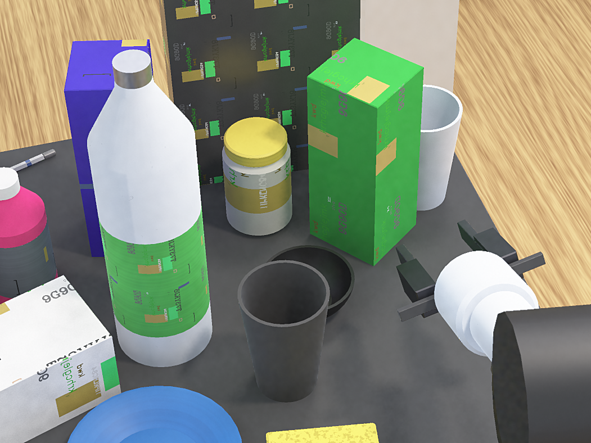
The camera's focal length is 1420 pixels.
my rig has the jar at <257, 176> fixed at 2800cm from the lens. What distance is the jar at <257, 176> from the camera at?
Roughly 134.3cm. The 2800cm figure must have the wrong number or unit.
